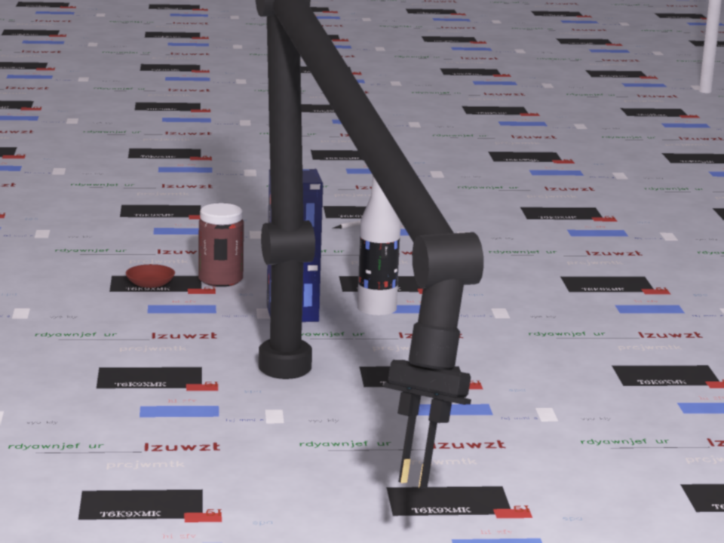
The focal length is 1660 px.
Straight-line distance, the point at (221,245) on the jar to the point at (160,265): 0.12 meters.
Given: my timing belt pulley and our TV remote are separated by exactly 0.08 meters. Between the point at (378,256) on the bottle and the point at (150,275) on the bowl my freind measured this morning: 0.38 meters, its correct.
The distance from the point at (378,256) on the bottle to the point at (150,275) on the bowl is 0.38 meters.
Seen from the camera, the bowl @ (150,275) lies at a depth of 2.57 meters.
